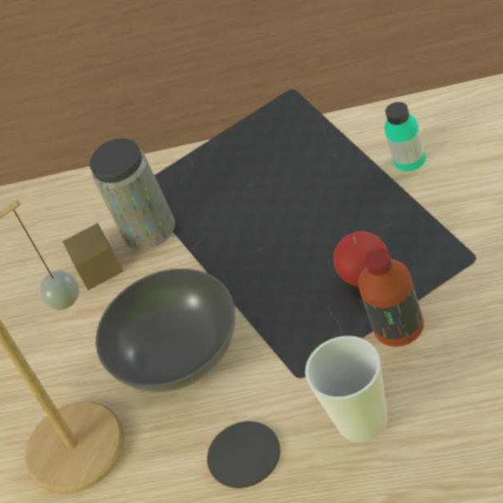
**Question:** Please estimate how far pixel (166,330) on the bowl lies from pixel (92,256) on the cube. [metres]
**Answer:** Somewhere around 0.15m.

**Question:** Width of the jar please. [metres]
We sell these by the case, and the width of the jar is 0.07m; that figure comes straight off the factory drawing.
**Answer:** 0.07m wide.

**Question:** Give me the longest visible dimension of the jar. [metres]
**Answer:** It's 0.16m long.

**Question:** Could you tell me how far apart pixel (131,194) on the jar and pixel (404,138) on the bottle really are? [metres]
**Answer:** Straight line: 0.35m.

